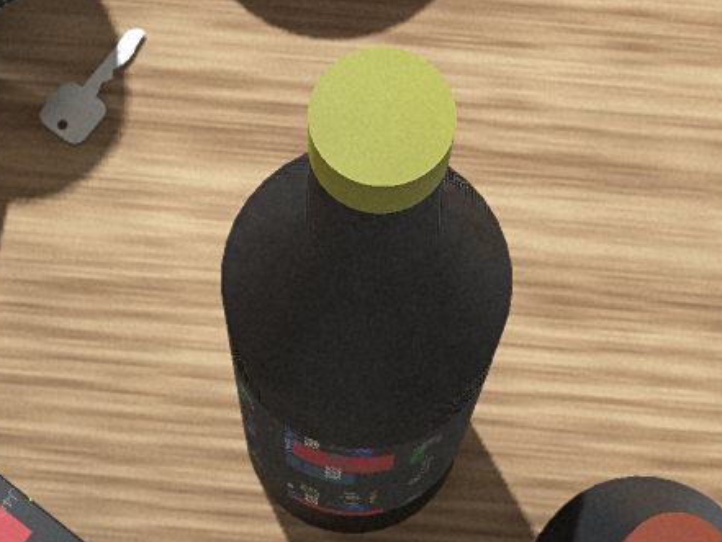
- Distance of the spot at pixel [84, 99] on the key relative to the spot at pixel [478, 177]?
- Somewhere around 0.149 m.
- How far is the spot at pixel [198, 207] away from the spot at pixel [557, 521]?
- Roughly 0.211 m.
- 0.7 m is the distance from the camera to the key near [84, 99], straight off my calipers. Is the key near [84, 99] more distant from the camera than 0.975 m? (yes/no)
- no
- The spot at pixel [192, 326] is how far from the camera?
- The depth is 0.679 m.
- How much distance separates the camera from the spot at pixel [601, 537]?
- 0.523 m from the camera.
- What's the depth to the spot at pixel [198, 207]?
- 0.693 m from the camera.
